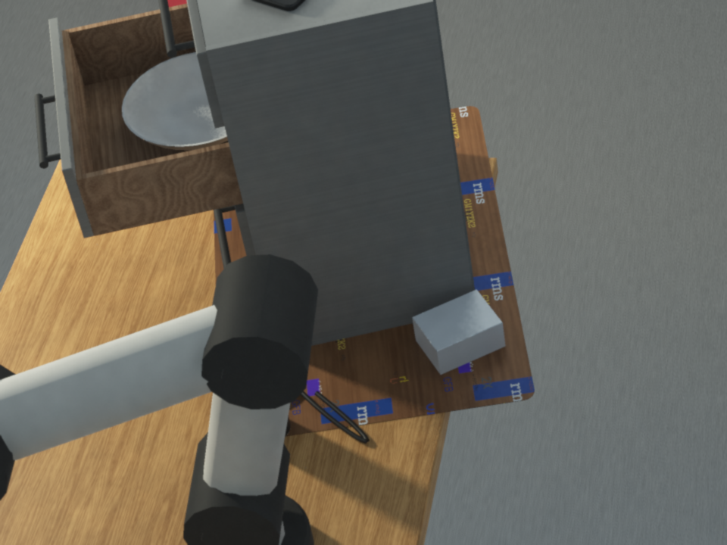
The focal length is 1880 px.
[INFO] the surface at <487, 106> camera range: 4.03 m
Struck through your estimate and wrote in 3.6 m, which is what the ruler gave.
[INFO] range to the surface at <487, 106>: 3.6 m
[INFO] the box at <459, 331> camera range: 2.04 m
